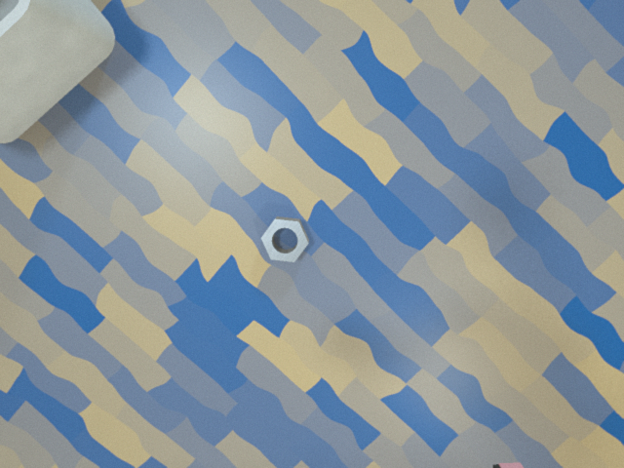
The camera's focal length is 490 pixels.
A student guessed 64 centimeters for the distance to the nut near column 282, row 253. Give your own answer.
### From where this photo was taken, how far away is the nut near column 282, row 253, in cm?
Around 31 centimeters.

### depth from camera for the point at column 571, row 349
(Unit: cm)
Around 33 centimeters.

